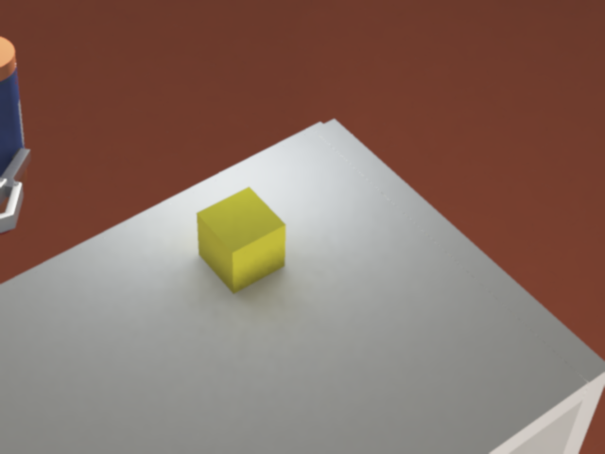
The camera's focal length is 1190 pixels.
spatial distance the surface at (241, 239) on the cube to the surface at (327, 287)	61 millimeters
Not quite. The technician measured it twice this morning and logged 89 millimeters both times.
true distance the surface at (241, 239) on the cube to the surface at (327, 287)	89 millimeters
